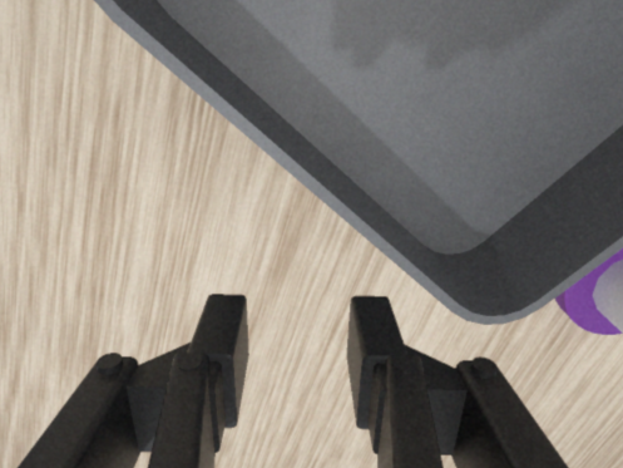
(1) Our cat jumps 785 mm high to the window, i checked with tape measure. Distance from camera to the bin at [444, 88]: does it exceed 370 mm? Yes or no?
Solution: No
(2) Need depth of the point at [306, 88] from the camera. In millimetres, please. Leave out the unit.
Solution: 264
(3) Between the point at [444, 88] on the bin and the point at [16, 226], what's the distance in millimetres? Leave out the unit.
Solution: 300
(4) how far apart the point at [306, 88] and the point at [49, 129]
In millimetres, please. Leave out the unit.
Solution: 164
